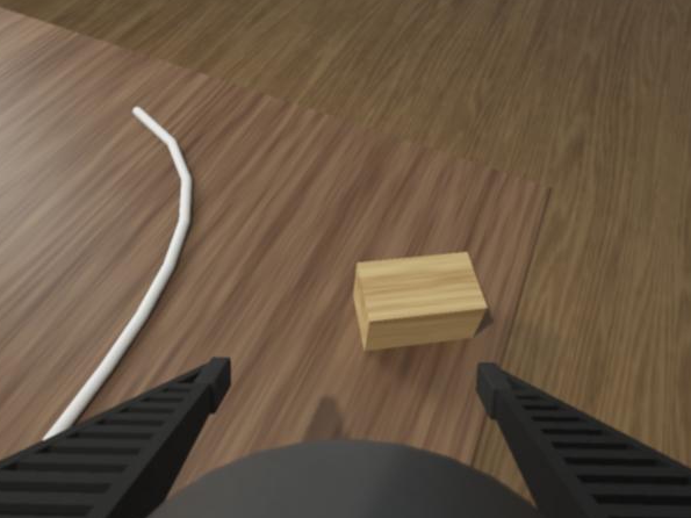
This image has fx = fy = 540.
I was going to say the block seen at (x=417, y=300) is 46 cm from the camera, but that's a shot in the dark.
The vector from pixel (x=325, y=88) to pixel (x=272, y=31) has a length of 37.5 cm.
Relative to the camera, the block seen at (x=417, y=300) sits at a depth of 24.6 cm.
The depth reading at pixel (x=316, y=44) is 191.8 cm.
